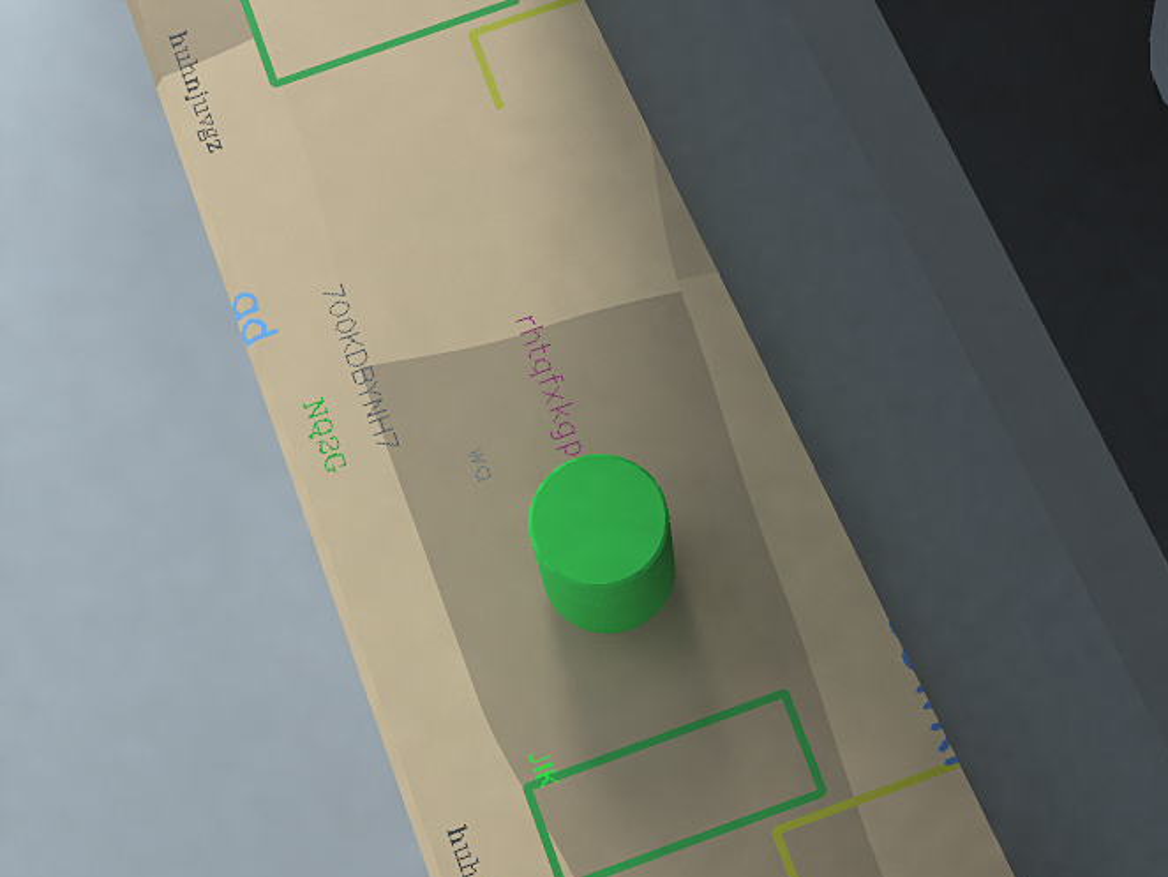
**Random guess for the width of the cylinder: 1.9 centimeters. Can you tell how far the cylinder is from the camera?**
Approx. 53.4 centimeters

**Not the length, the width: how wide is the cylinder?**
Approx. 2.3 centimeters

